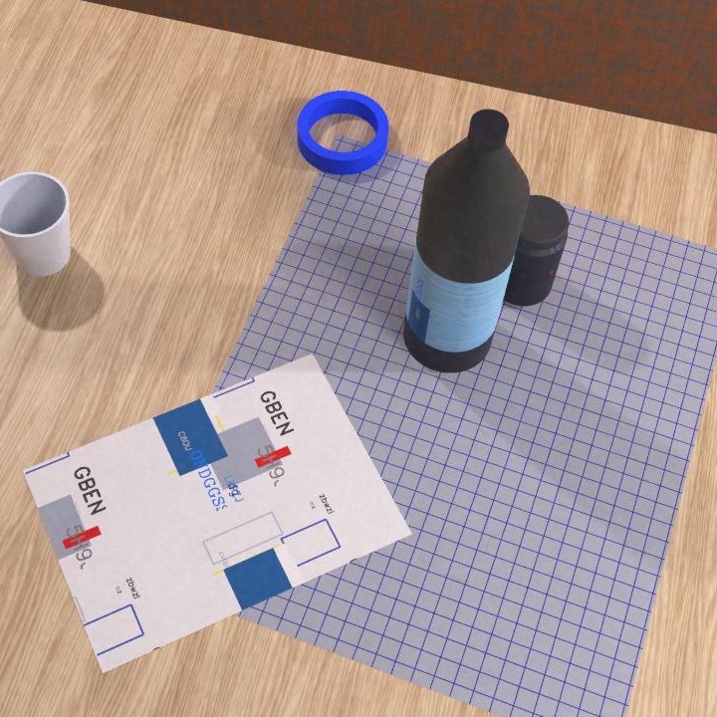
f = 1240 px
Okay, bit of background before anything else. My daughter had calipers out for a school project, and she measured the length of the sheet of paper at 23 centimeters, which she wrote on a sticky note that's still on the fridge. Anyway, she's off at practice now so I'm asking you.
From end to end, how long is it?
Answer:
23 centimeters
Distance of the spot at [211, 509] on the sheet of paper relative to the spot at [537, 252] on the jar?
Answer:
Around 30 centimeters
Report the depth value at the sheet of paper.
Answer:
Around 87.6 centimeters
